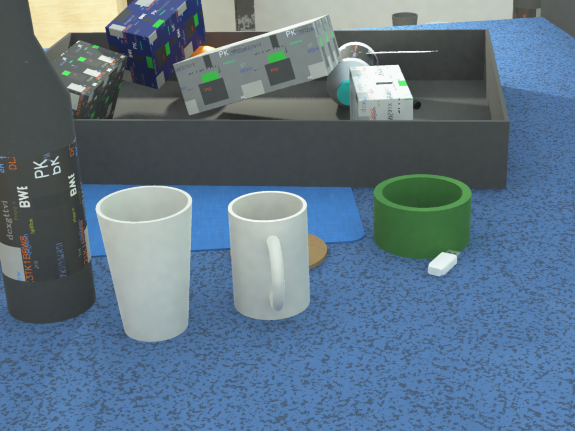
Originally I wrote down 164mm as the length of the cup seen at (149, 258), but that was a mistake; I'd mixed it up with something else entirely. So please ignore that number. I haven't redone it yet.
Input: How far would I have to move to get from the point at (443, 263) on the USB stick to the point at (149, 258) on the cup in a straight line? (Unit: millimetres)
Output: 278
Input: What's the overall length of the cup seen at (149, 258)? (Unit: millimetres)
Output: 126
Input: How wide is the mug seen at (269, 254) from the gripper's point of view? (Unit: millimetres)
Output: 64
